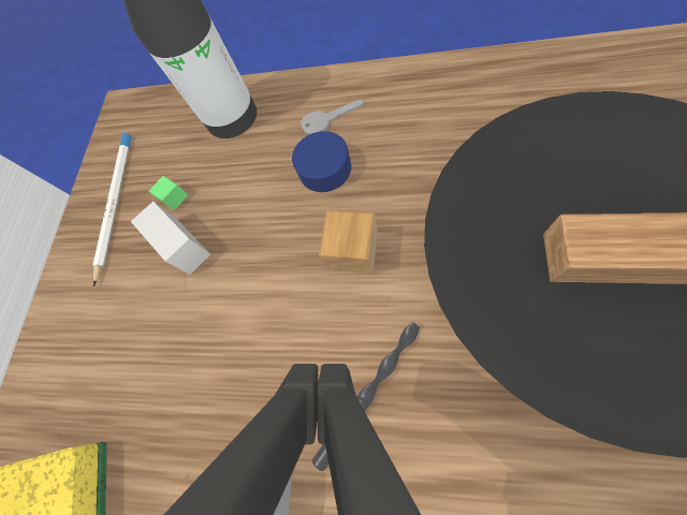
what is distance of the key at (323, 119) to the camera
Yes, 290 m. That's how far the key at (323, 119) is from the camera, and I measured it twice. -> About 286 millimetres, going by the photo. Is 290 m a typo?
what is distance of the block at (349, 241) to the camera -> Approx. 212 millimetres
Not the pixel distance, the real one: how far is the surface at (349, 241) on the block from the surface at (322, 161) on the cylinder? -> Approx. 73 millimetres
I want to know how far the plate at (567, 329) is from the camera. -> Approx. 199 millimetres
